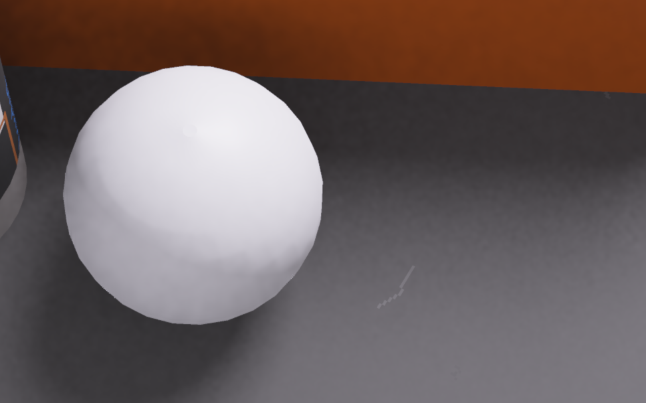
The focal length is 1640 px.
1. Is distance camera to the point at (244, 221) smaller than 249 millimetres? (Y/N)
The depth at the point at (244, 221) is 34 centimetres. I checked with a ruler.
N
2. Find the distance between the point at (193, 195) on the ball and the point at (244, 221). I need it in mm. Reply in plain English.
Straight line: 12 millimetres.
